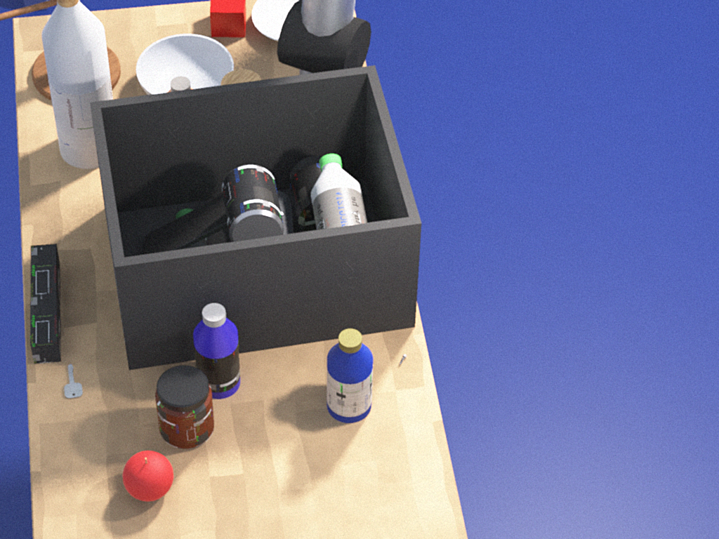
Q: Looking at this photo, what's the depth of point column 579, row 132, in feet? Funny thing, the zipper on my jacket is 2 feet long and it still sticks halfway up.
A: It's 13 feet away.
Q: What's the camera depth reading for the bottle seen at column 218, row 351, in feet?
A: Its depth is about 8 feet.
